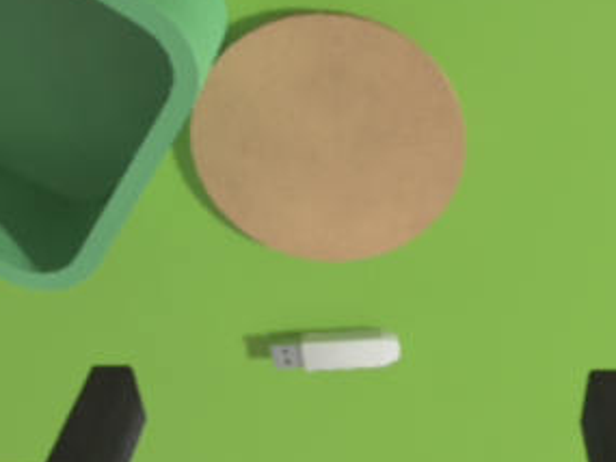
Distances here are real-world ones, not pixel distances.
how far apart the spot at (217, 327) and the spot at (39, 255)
They're about 80 mm apart.
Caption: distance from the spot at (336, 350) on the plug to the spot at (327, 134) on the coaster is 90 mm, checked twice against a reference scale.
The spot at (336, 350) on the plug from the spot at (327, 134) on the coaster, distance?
According to the information above, 90 mm.
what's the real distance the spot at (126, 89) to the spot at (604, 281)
I get 180 mm.
